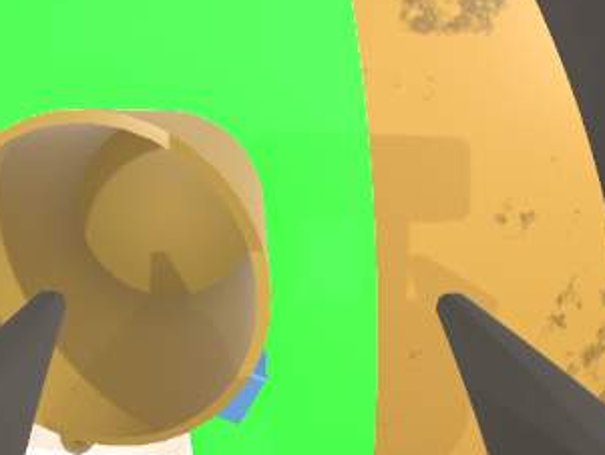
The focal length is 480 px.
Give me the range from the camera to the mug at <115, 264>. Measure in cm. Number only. 20.6
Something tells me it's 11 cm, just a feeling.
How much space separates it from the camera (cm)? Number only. 20.6
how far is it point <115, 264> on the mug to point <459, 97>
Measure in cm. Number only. 17.4
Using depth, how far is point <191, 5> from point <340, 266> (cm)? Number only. 13.4
